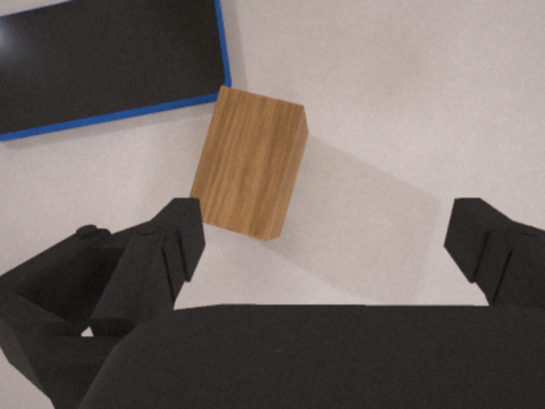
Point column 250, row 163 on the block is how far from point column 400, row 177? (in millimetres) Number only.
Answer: 89
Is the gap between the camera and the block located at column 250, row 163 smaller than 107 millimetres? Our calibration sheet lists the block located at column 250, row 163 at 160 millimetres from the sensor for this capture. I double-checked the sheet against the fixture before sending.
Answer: no
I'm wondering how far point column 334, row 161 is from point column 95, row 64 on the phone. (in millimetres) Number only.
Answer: 166
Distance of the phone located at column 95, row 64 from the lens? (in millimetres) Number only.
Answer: 225
